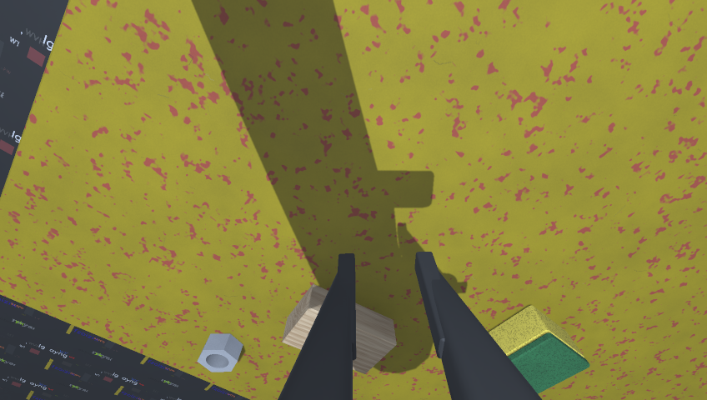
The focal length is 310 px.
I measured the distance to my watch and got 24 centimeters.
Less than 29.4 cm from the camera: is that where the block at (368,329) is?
Yes.
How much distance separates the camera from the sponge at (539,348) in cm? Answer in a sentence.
The sponge at (539,348) sits about 24.7 cm away.
